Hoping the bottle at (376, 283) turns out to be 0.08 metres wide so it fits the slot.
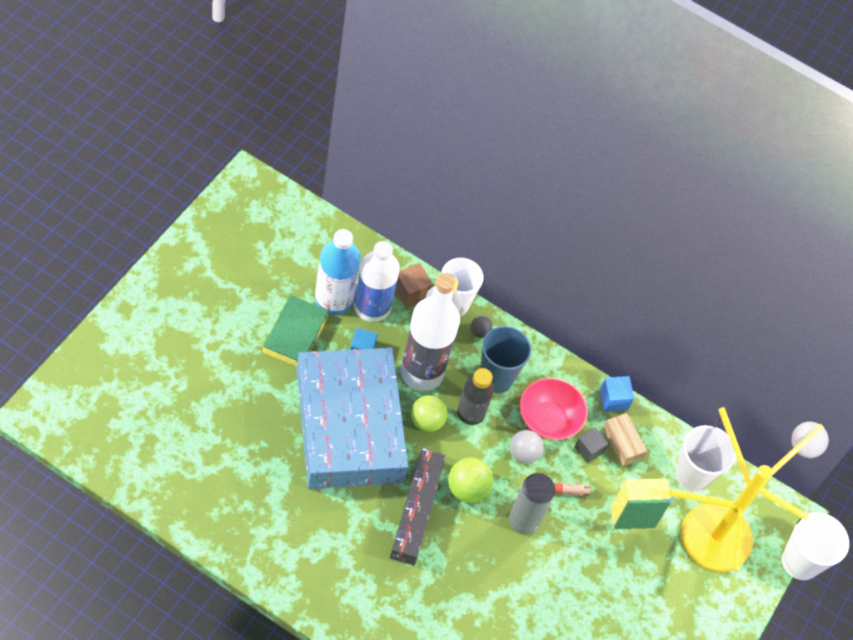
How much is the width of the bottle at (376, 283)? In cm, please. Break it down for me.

Distance ≈ 267.5 cm
Edge pixels: (358, 278), (395, 284)
Size in the image = √((395 - 358)² + (284 - 278)²) = 37 px
Focal length ≈ 1580 px
Physical size = distance · size in the image / focal length = 267.5 · 37 / 1580 = 6.3 cm
